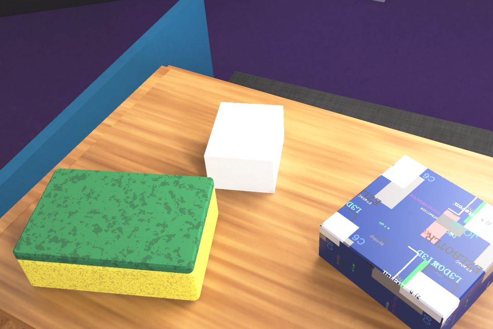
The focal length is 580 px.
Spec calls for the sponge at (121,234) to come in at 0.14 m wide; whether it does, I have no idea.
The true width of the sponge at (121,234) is 0.069 m.
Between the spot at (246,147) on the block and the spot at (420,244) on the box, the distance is 0.118 m.
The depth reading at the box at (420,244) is 0.295 m.
